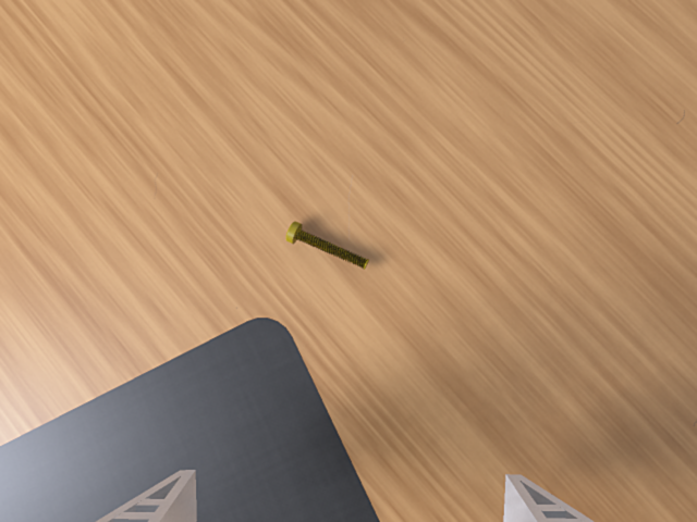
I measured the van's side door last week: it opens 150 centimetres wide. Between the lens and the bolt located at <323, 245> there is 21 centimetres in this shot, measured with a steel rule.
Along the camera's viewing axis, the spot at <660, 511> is 19.4 centimetres out.
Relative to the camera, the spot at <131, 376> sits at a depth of 21.9 centimetres.
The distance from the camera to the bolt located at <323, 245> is 21 centimetres.
